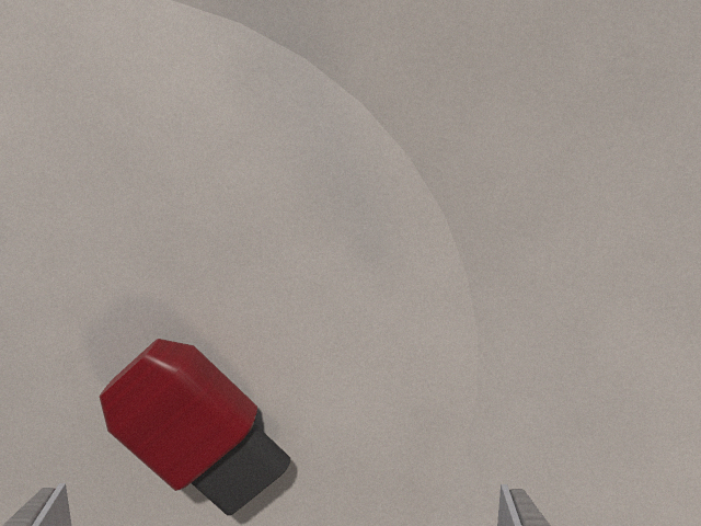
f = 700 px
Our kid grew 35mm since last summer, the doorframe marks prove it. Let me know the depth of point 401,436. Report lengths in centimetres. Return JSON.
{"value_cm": 14.7}
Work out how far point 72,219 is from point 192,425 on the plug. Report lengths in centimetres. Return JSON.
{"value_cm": 4.6}
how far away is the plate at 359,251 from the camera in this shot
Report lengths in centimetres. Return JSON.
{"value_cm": 13.5}
